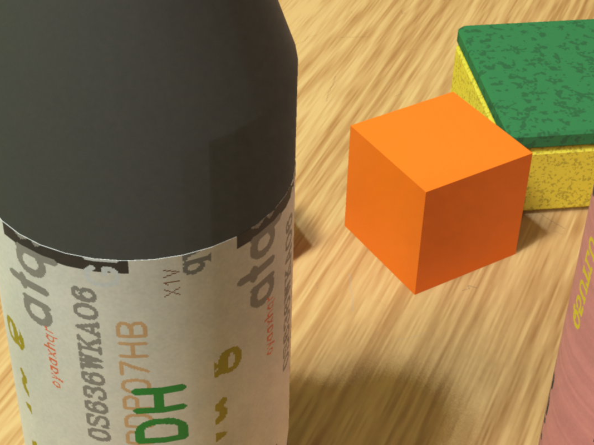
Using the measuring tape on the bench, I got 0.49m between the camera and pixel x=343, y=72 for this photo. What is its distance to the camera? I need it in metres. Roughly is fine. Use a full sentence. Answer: Seen from the camera, pixel x=343, y=72 lies at a depth of 0.49m.
